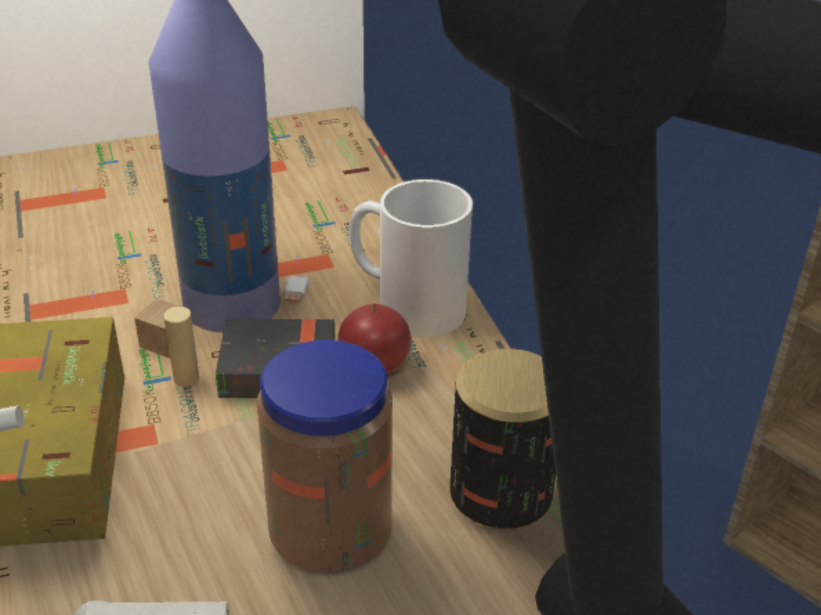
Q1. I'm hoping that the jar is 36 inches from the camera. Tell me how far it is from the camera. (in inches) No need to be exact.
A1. Around 26 inches

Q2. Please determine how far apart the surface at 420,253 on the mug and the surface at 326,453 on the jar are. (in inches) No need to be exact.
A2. Around 11 inches

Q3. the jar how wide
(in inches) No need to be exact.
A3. Around 3 inches

